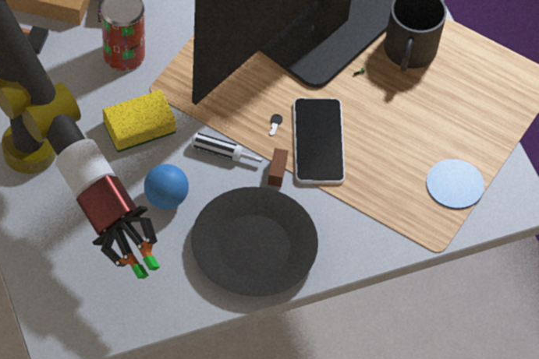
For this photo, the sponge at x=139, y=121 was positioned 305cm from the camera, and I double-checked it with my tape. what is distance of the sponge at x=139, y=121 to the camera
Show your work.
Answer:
Depth ~ 305.0 cm (as stated)
There's nothing to calculate: the depth is 305.0 cm.
